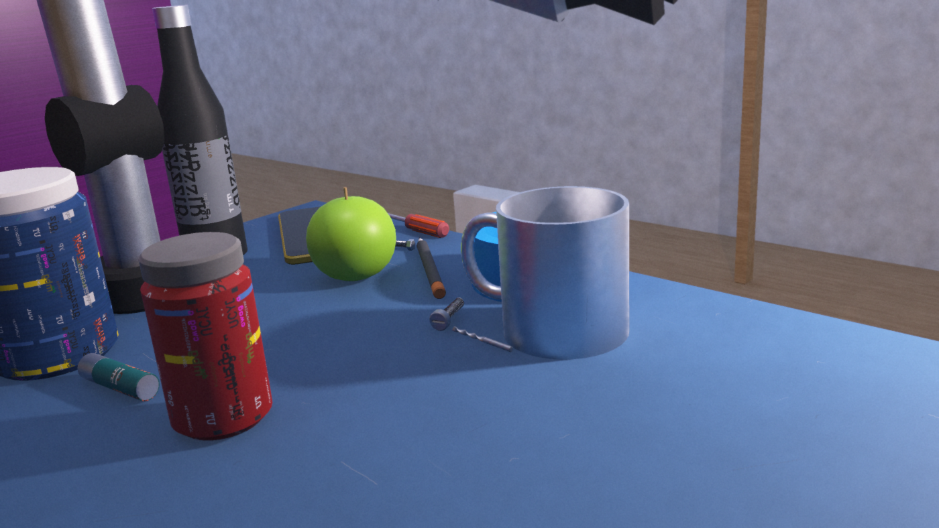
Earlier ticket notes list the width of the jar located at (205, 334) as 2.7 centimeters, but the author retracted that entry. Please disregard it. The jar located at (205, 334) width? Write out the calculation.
Distance ≈ 47.2 cm
Edges: (153, 346), (259, 325)
Apparent span = √((259 - 153)² + (346 - 325)²) = 108 px
Focal length ≈ 830 px
Actual span = distance × apparent span / focal length = 47.2 × 108 / 830 = 6.1 cm
